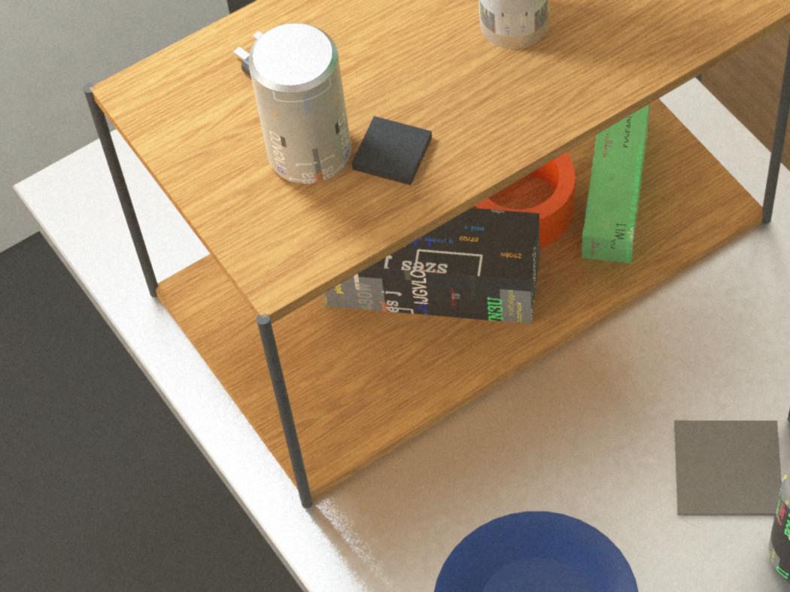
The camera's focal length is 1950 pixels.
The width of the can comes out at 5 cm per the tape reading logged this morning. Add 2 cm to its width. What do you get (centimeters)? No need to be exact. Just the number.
7
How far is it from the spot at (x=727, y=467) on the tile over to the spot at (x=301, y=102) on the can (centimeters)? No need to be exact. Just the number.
41
